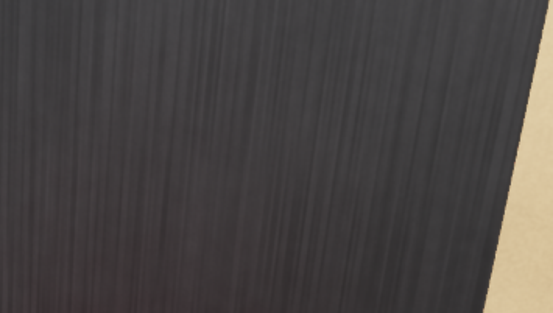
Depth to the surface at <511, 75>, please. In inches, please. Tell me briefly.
Measured from the camera, the surface at <511, 75> is 5.3 in away.
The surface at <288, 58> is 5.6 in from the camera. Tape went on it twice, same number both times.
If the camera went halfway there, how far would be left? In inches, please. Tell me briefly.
That would be 2.8 in.
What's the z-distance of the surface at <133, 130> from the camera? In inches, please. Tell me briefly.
The distance from the camera to the surface at <133, 130> is 6 in.
